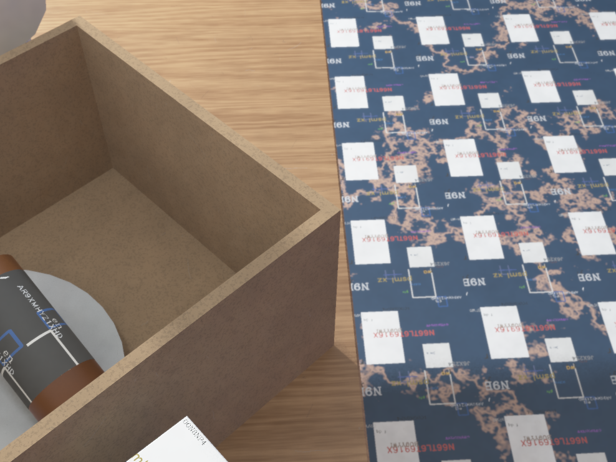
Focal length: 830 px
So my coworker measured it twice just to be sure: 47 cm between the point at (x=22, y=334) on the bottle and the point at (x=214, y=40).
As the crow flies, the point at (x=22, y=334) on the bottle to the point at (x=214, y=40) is 47 cm.
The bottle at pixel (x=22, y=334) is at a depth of 58.5 cm.
